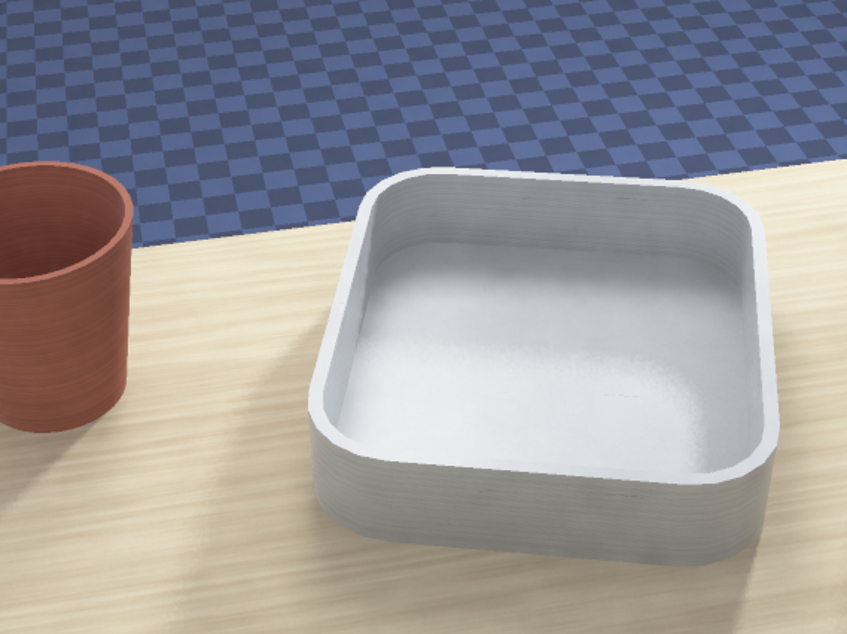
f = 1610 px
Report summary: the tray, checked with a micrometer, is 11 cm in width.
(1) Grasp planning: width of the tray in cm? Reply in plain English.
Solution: I'll go with the given 11 centimetres.
